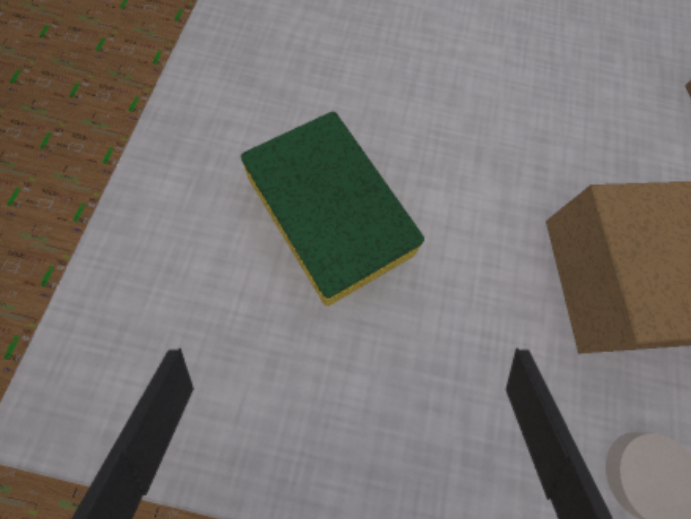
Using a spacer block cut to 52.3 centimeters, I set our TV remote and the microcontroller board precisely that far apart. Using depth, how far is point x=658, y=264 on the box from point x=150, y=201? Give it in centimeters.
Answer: Around 27.4 centimeters, point to point.
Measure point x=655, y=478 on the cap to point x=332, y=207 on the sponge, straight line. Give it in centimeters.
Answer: Somewhere around 21 centimeters.
